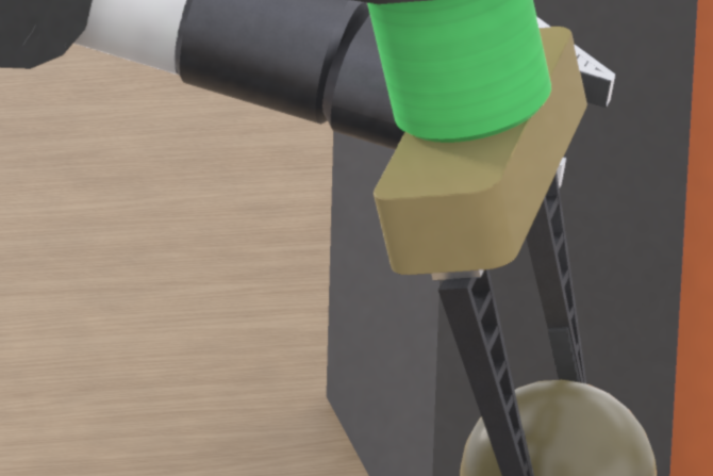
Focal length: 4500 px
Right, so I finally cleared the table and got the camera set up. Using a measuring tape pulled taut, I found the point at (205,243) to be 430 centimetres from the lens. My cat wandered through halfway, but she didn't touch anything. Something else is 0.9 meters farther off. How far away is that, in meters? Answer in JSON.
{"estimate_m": 5.2}

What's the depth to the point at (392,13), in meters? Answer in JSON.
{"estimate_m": 1.43}

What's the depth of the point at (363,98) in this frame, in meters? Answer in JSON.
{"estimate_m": 1.63}

